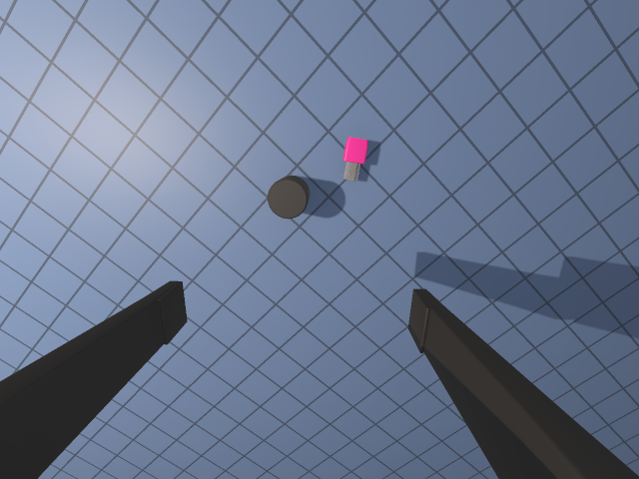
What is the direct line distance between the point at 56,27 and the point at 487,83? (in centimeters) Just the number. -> 34.5
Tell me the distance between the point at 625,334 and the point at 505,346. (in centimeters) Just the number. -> 12.4
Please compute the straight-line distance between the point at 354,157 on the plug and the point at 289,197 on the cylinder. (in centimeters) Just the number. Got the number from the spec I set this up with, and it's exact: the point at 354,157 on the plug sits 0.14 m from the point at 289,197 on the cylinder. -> 14
